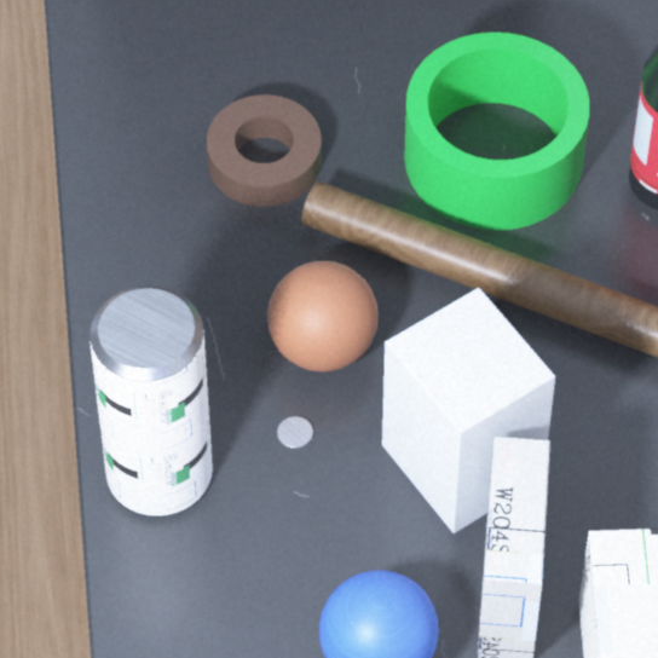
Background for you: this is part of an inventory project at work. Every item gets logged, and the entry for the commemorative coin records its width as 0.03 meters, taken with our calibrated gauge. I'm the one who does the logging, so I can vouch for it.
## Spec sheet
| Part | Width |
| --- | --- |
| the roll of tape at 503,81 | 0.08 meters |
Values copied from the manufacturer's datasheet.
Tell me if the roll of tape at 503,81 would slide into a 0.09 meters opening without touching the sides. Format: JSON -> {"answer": true}
